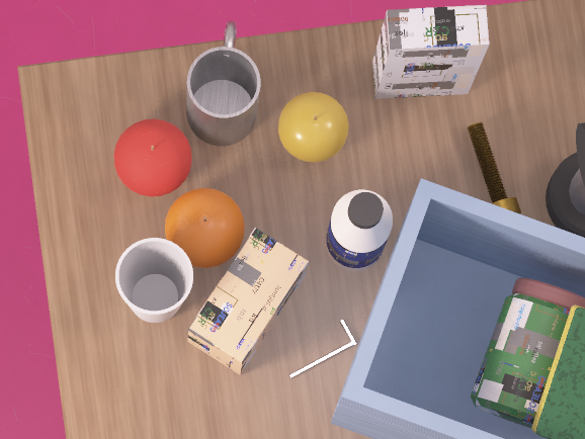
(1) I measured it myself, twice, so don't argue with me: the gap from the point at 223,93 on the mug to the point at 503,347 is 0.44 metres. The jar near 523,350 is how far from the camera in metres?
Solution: The camera is 2.67 meters from the jar near 523,350.
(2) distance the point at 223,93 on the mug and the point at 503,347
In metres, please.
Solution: 0.44 meters
